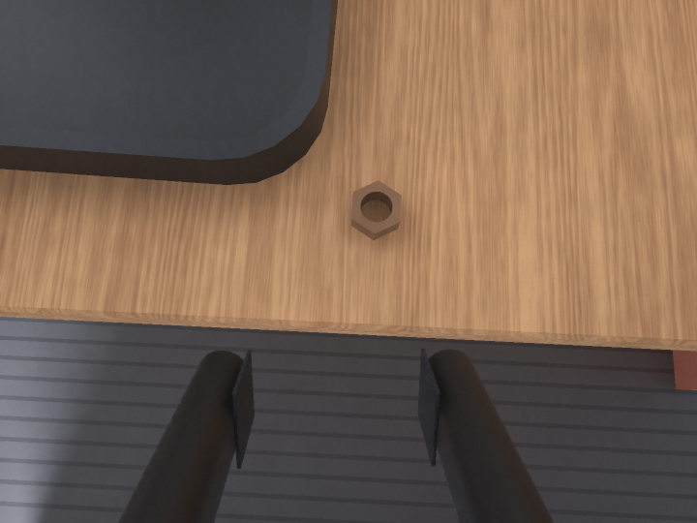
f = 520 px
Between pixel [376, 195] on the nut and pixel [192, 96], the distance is 91 mm.
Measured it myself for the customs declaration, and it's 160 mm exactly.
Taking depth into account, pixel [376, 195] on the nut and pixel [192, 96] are 160 mm apart.
